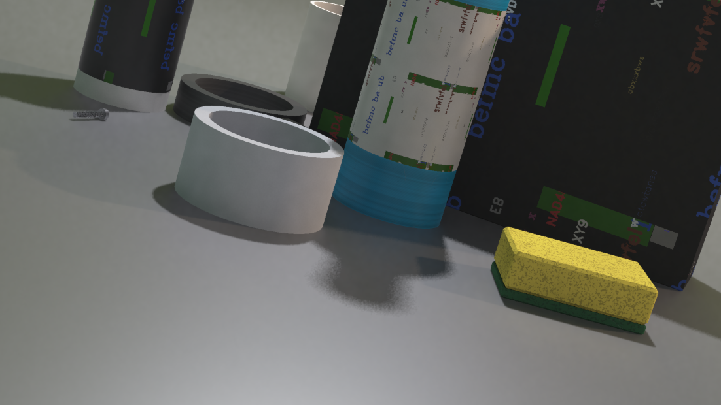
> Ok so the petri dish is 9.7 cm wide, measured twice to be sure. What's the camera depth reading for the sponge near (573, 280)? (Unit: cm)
About 88.8 cm
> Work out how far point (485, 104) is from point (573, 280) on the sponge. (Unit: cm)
About 20.7 cm
